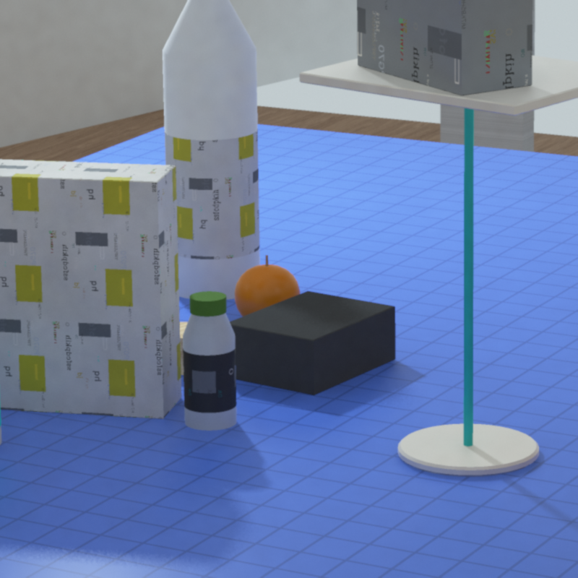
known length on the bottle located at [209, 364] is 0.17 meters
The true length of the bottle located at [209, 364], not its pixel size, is 0.17 meters.
